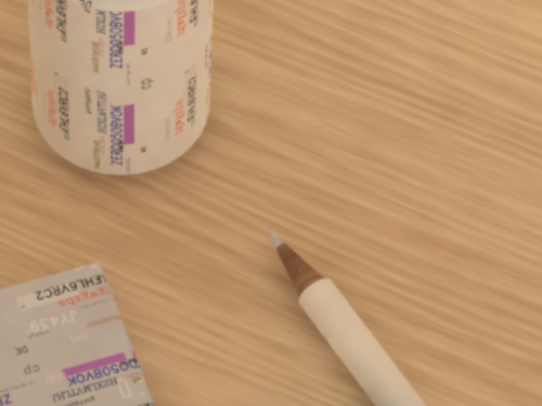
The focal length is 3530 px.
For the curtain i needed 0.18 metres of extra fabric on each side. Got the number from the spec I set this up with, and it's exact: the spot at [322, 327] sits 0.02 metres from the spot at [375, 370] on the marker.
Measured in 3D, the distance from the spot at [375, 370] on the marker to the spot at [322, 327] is 0.02 metres.
